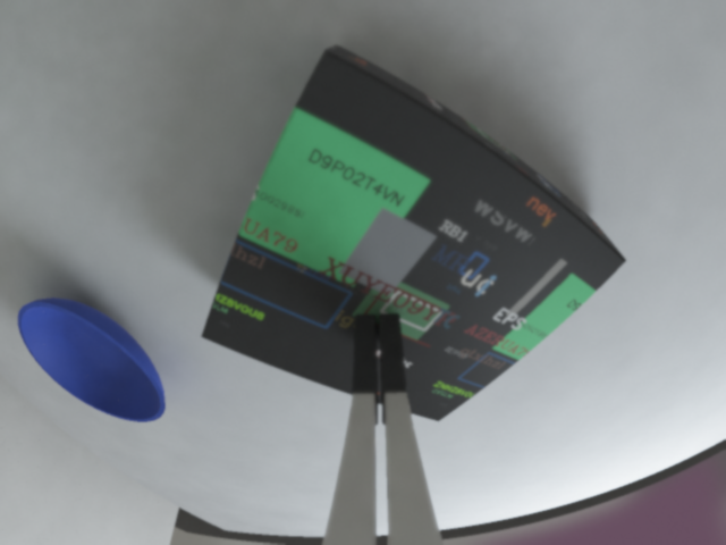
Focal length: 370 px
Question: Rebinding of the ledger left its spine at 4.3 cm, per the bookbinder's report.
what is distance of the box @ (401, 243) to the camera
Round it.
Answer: about 10 cm

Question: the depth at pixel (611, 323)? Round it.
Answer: about 15 cm

